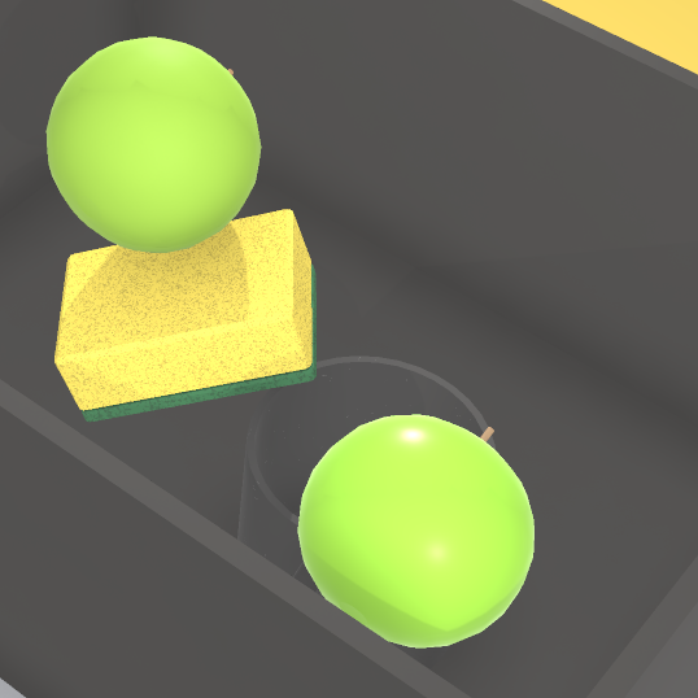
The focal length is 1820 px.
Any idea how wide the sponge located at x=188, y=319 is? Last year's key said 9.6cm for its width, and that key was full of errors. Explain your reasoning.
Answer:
Distance from the camera ≈ 69.6 cm
Edge pixels: (173, 252), (201, 401)
Span in the image = sqrt((201 - 173)^2 + (401 - 252)^2) = 152 px
Real span = distance from the camera * span in the image / focal length = 69.6 * 152 / 1820 = 5.8 cm
